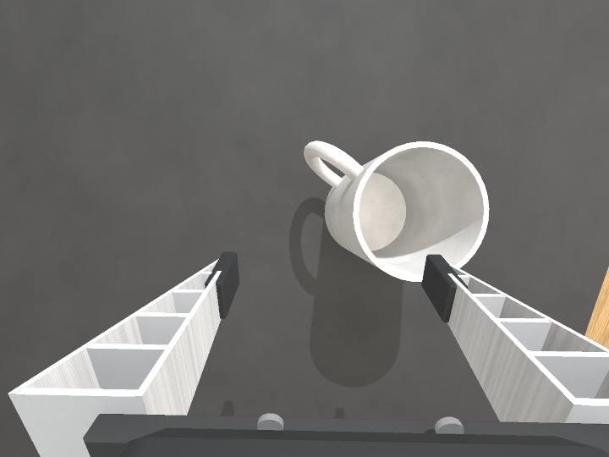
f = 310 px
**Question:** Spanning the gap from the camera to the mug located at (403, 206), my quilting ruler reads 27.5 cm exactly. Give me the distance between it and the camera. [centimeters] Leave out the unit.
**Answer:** 27.5

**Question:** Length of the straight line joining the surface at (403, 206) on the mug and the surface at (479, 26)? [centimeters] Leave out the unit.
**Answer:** 17.5

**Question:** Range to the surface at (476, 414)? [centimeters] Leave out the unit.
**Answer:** 29.6

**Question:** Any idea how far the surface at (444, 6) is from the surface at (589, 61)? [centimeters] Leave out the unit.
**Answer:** 14.8

